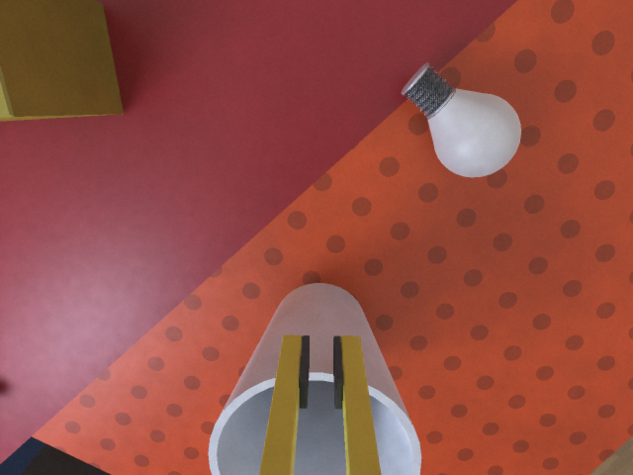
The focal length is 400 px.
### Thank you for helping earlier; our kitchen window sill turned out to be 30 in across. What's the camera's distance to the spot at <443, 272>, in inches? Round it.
Measured from the camera, the spot at <443, 272> is 9 in away.

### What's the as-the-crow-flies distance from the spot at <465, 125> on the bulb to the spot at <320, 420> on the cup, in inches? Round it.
A straight line from the spot at <465, 125> on the bulb to the spot at <320, 420> on the cup would be 6 in long.

